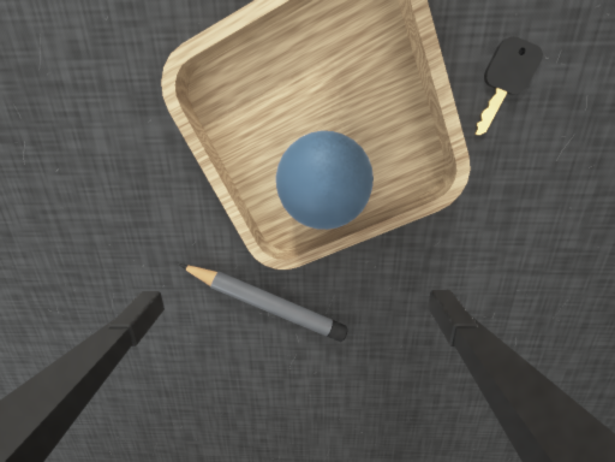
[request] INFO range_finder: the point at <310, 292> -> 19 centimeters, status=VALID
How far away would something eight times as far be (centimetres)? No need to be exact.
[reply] 152 centimeters
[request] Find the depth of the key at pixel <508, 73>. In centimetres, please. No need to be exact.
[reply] roughly 14 centimeters
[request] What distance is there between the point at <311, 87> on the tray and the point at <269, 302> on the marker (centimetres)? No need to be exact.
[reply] roughly 13 centimeters
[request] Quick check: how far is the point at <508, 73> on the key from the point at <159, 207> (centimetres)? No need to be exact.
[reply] roughly 20 centimeters
